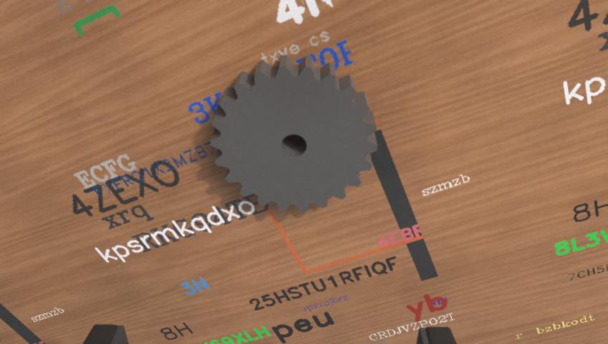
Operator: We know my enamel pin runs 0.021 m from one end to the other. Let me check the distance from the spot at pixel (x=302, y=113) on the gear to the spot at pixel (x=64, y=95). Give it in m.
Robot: 0.079
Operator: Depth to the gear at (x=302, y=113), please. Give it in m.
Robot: 0.151
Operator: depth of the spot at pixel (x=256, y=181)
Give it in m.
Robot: 0.165
